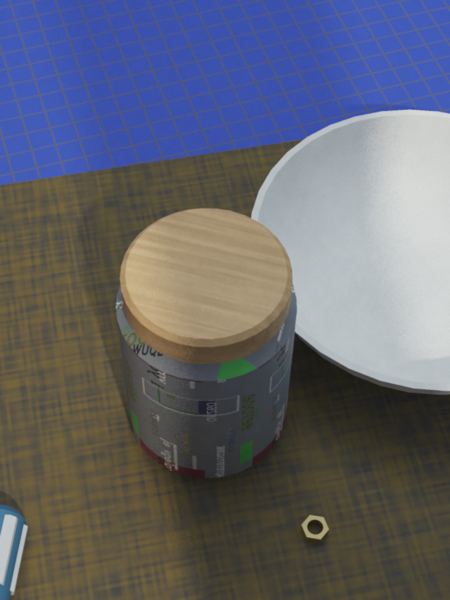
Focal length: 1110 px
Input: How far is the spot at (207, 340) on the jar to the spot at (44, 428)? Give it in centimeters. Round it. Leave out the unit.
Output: 13
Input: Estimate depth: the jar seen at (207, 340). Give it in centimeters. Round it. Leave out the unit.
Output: 38
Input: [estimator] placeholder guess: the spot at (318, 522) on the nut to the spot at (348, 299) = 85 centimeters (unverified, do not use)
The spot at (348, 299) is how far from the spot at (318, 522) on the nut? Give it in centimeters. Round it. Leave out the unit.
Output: 11
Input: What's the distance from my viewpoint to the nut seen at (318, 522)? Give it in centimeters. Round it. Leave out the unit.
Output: 45
